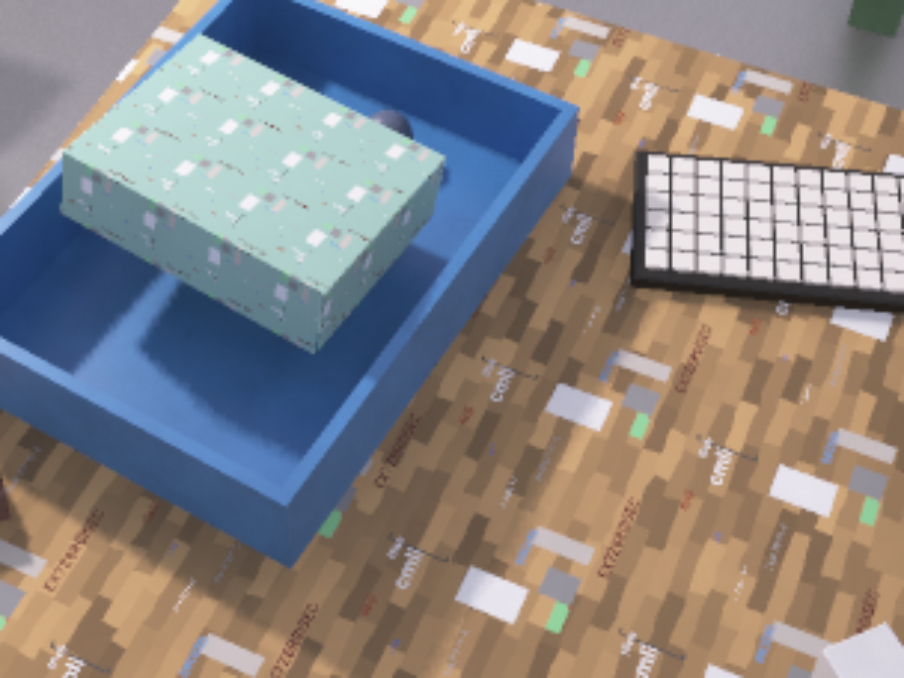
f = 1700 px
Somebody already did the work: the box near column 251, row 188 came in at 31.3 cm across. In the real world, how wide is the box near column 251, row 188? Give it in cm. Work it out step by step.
Actual size = 31.3 cm (your figure)
So the width is 31.3 cm.
